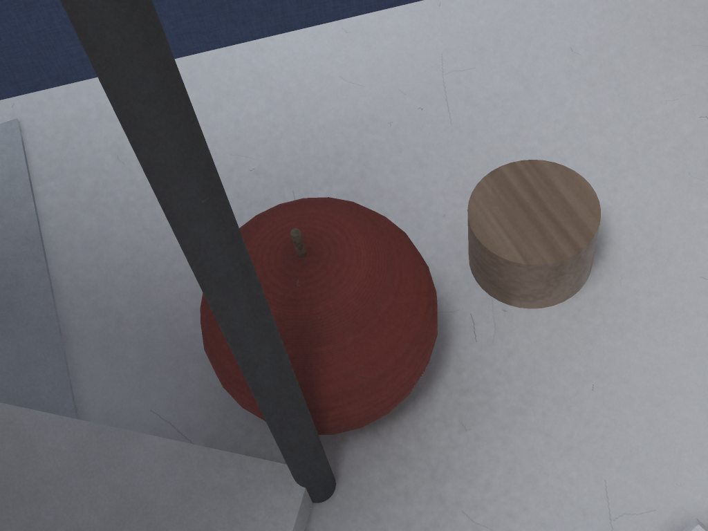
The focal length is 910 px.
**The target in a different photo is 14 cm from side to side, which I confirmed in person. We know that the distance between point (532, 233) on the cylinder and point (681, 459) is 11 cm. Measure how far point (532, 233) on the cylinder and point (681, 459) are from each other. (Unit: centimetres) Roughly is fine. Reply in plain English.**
A string stretched from point (532, 233) on the cylinder to point (681, 459) would measure 11 cm.

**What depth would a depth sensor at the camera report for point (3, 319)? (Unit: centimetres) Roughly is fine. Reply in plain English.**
The camera is separated from point (3, 319) by 44 cm.

